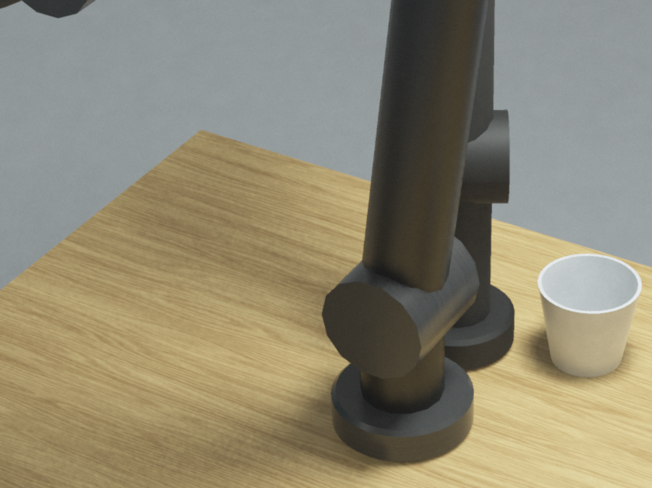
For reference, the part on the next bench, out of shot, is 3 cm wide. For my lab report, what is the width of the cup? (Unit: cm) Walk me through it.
Distance ≈ 191.9 cm
Edges: (545, 322), (636, 306)
Size in the image = sqrt((636 - 545)^2 + (322 - 306)^2) = 92 px
Focal length ≈ 2180 px
Physical size = distance * size in the image / focal length = 191.9 * 92 / 2180 = 8.1 cm
